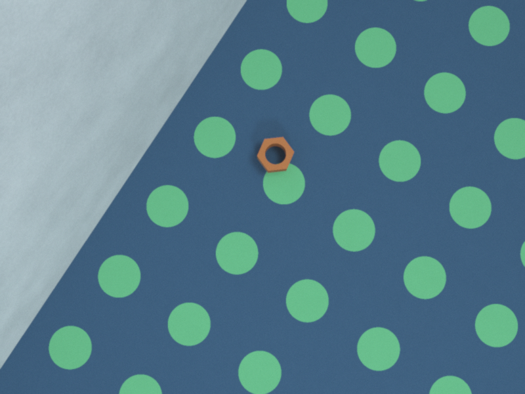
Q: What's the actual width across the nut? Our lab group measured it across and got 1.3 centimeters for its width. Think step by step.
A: True size = 1.3 cm (given)
Answer: 1.3 cm
